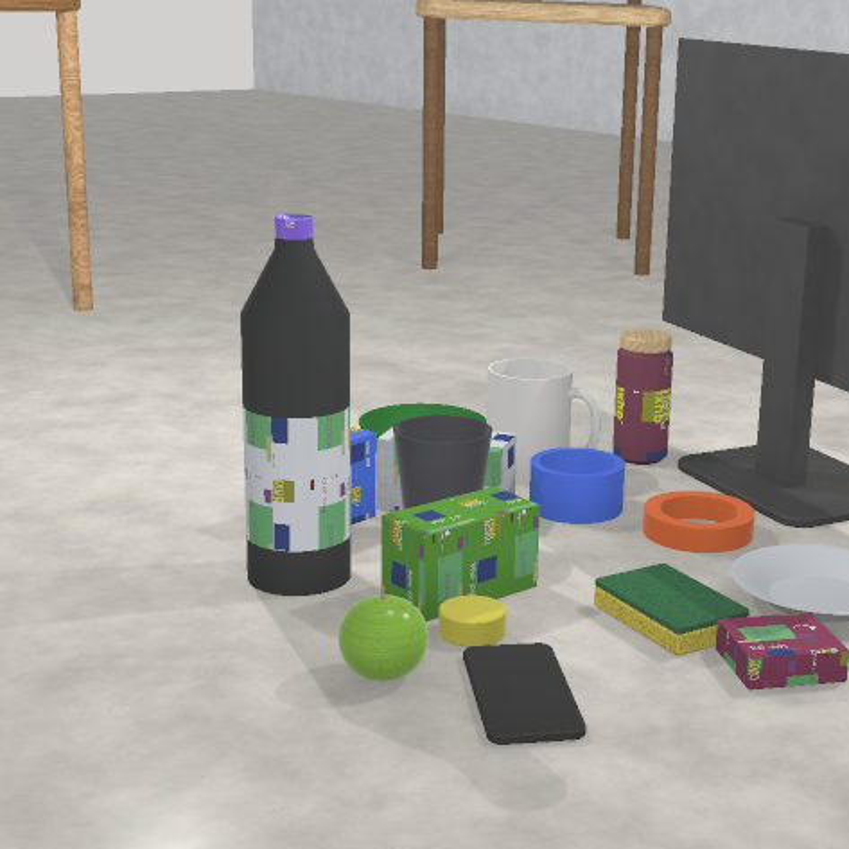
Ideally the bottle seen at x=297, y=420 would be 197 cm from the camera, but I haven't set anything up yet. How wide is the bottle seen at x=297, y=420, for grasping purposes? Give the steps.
Distance from the camera ≈ 121.5 cm
Edge pixels: (243, 404), (349, 404)
Size in the image = 349 - 243 = 106 px
Focal length ≈ 1490 px
Physical size = distance from the camera · size in the image / focal length = 121.5 · 106 / 1490 = 8.6 cm
